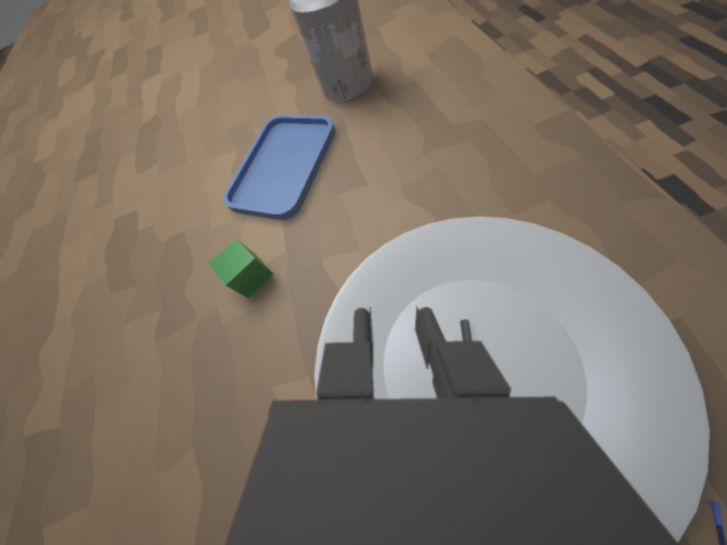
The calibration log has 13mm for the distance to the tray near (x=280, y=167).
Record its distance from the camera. I think there's been a mix-up: it looks like 371mm, not 13mm.
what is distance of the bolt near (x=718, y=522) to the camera 165mm
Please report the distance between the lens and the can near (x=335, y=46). 333mm
